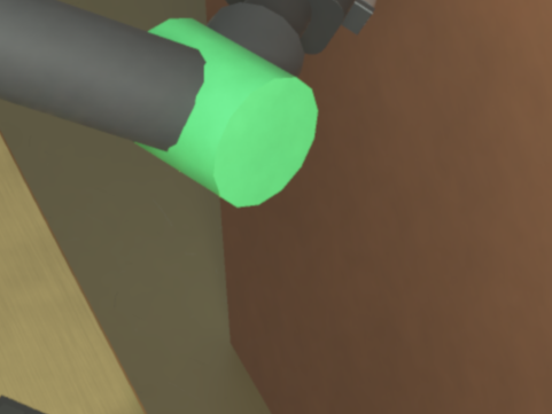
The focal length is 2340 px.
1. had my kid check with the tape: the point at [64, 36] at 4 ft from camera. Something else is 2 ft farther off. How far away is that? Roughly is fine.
That would be 6 ft.
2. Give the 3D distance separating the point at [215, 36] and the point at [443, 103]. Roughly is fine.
Straight line: 1 ft.
